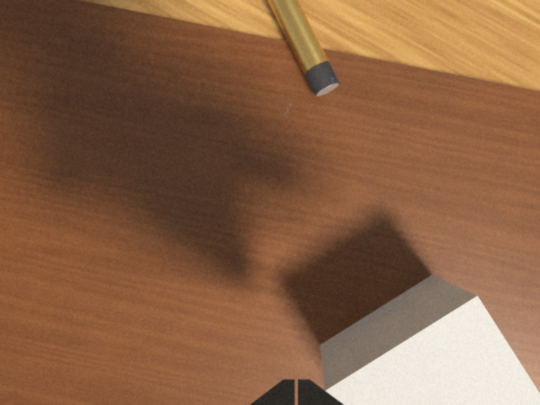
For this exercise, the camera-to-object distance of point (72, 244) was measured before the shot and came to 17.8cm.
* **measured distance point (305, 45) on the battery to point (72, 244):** 10.5cm
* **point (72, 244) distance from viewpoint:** 17.8cm
